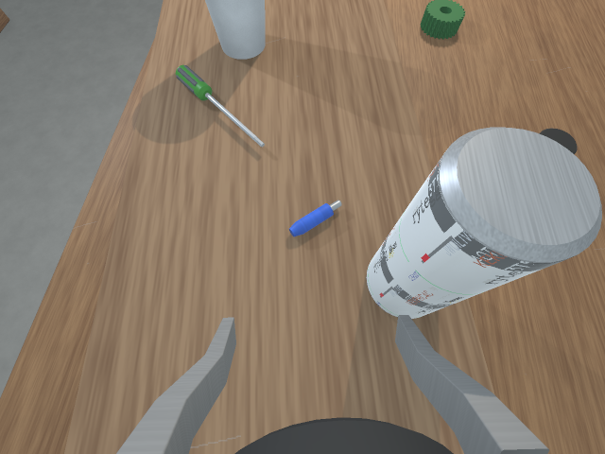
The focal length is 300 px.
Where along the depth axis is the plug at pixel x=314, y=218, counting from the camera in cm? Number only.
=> 23
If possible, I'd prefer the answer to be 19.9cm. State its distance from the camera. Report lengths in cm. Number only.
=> 23
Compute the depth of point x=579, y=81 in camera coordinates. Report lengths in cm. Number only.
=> 31.2
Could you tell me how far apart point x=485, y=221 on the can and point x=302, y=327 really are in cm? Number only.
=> 14.6
